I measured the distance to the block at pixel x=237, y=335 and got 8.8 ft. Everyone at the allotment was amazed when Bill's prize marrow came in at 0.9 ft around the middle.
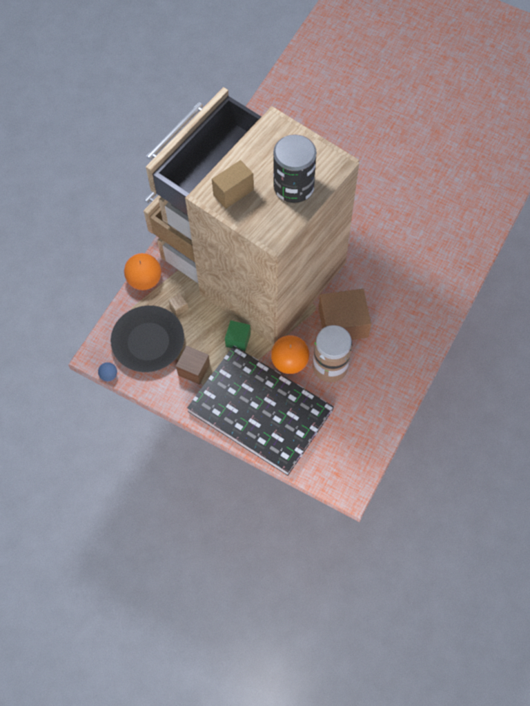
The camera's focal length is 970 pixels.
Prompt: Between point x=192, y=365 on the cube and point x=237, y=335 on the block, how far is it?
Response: 0.5 ft

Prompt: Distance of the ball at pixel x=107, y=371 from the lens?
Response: 8.7 ft

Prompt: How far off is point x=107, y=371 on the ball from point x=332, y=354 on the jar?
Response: 2 ft

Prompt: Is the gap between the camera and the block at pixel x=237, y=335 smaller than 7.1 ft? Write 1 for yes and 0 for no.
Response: 0

